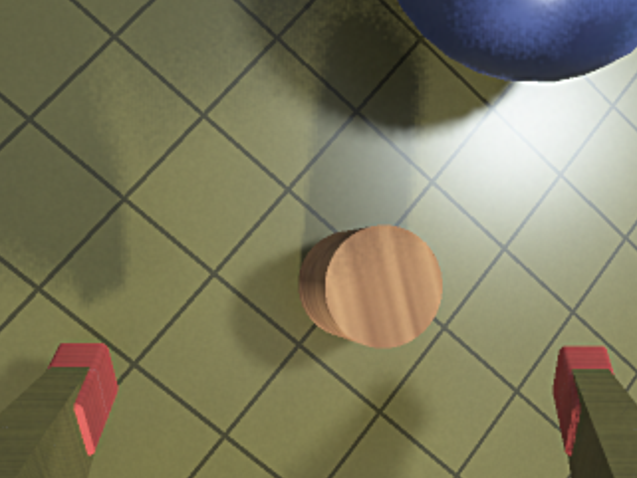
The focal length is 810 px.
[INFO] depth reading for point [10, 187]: 17 centimeters
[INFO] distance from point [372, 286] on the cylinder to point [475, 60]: 4.9 centimeters
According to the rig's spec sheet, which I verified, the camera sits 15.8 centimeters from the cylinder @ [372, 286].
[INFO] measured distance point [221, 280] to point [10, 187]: 4.5 centimeters
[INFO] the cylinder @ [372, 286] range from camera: 15.8 centimeters
